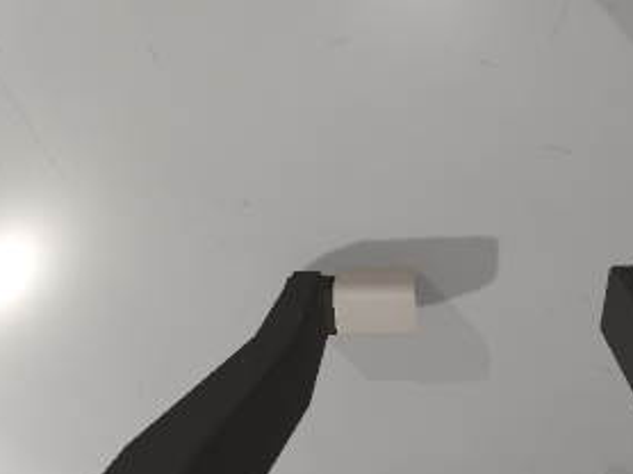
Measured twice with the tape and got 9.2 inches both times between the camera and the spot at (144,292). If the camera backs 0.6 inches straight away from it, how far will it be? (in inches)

That would be 9.8 inches.

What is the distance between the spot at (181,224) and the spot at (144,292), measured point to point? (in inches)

I get 1.7 inches.

